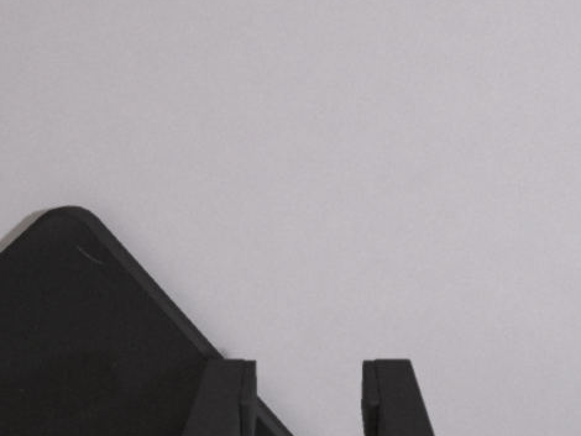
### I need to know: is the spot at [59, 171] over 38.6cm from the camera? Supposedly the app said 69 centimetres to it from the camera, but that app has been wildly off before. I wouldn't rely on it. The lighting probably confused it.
No

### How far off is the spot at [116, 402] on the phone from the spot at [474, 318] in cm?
Roughly 10cm

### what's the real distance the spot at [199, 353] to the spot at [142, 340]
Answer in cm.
Roughly 1.6cm

